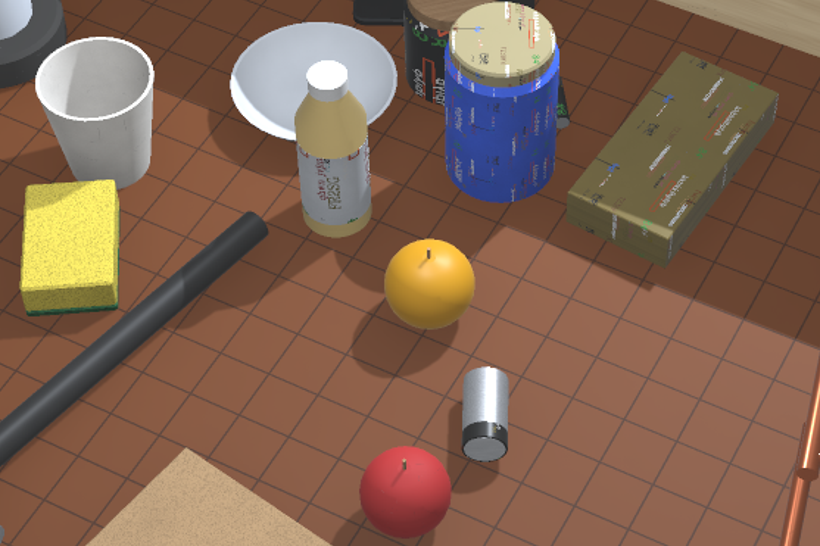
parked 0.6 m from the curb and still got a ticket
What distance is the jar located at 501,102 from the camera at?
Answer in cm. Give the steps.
True span ≈ 16.1 cm
Edges: (502, 2), (502, 202)
Span in pixels = 202 - 2 = 200 px
Focal length ≈ 2080 px
Distance = focal length × true span / span in pixels = 2080 × 16.1 / 200 = 167.4 cm
